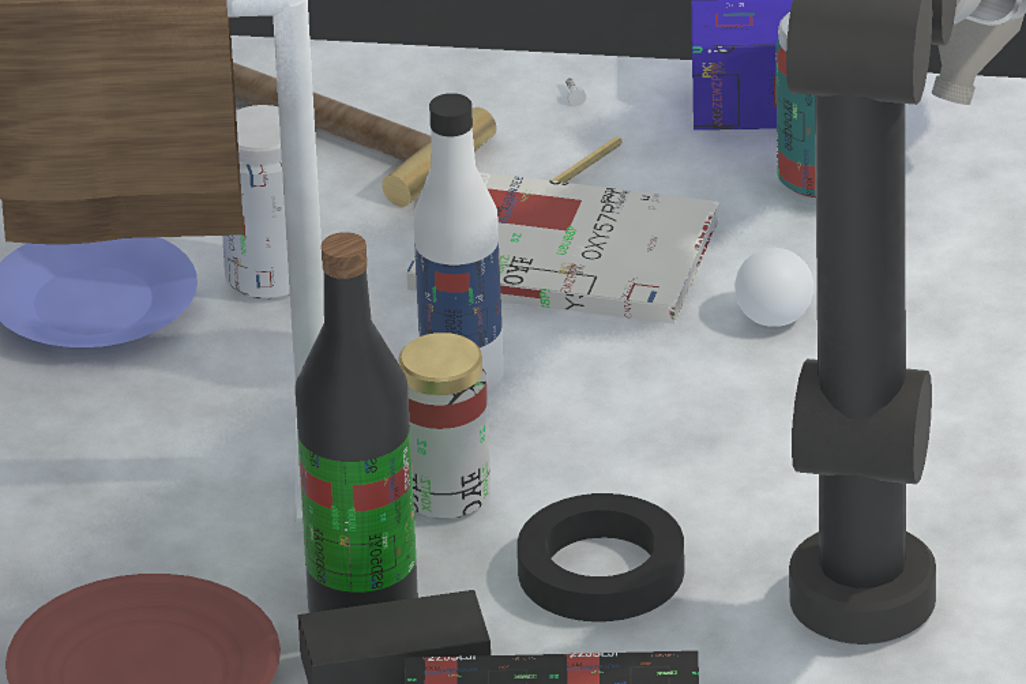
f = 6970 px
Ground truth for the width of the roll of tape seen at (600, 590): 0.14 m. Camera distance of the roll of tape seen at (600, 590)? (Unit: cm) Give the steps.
Real span ≈ 14.0 cm (given)
Edge pixels: (518, 557), (683, 557)
Span in pixels = 683 − 518 = 165 px
Depth = focal length × real span / span in pixels = 6970 × 14.0 / 165 = 591.4 cm
